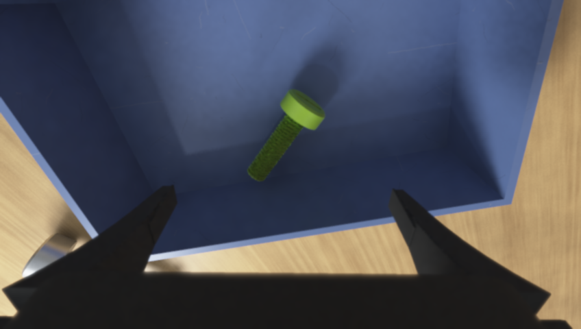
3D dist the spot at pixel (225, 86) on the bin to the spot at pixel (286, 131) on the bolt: 4.1 centimeters
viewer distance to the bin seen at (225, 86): 15.1 centimeters
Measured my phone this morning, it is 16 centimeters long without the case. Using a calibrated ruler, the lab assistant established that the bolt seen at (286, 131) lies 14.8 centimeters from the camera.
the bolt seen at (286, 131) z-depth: 14.8 centimeters
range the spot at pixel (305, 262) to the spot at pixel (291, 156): 9.7 centimeters
